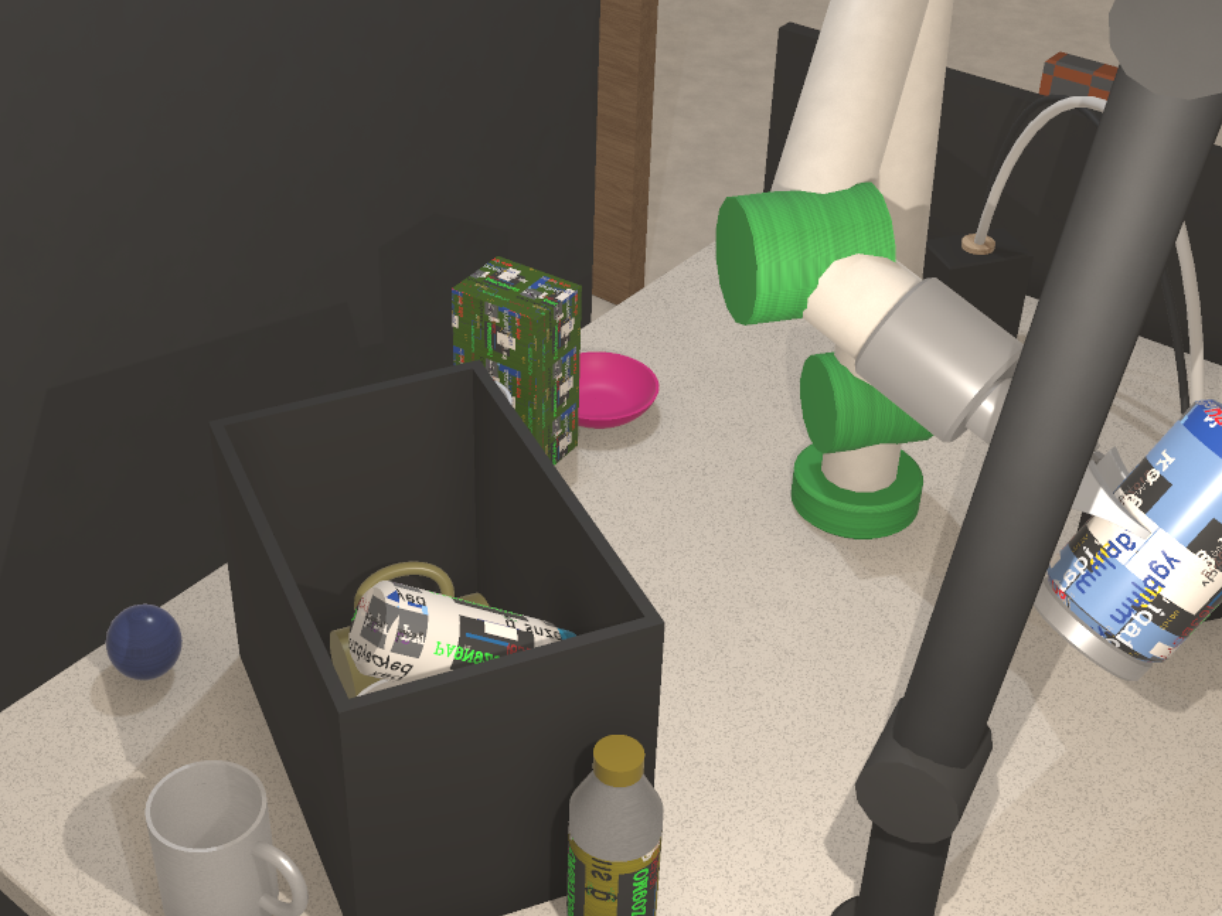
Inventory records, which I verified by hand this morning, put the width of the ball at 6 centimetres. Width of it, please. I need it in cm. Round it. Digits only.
6
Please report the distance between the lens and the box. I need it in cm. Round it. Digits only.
151
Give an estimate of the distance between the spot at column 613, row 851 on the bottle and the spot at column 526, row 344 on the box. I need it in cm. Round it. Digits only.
54
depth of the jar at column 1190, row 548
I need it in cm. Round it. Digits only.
101
